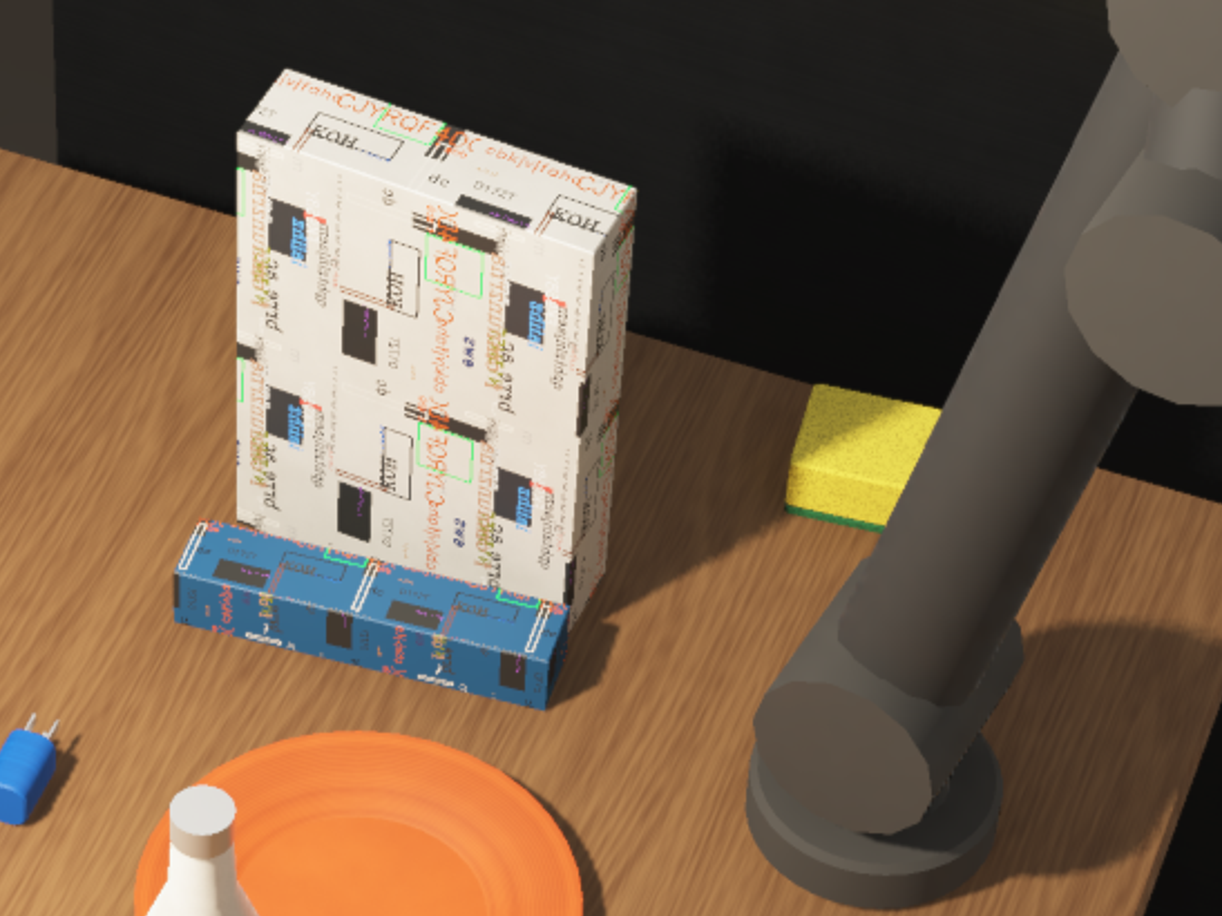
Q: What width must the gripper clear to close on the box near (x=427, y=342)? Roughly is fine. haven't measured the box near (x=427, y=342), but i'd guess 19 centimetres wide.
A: roughly 21 centimetres
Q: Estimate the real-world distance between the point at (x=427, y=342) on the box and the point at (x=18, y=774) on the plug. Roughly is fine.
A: roughly 31 centimetres
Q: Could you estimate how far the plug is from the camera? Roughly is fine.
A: roughly 250 centimetres
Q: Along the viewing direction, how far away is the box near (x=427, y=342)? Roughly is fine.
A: roughly 252 centimetres
